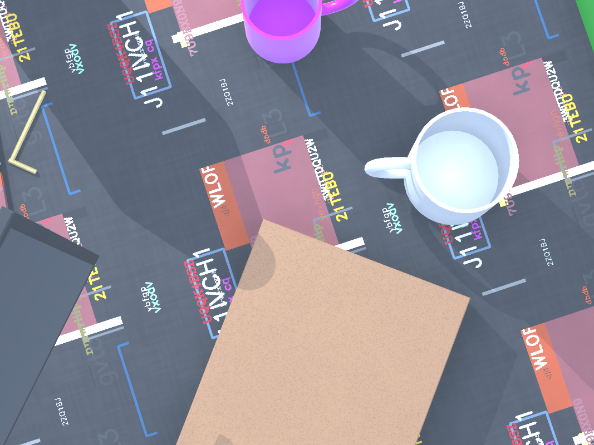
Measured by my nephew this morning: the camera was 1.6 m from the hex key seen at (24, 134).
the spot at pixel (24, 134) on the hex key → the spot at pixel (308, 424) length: 0.42 m.
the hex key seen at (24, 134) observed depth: 1.6 m.
